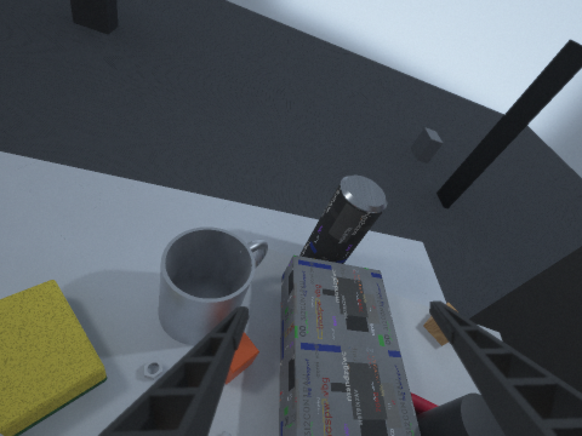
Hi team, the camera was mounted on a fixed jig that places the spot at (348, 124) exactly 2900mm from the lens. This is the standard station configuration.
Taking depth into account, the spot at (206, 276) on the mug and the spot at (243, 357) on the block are 112mm apart.
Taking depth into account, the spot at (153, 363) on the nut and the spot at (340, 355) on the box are 172mm apart.
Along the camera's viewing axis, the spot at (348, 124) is 2900mm out.
